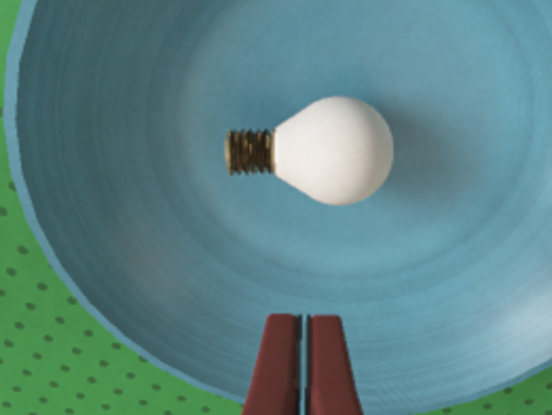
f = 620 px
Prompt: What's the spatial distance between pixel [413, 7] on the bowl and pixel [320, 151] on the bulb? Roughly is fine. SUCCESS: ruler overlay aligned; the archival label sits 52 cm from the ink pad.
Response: 5 cm

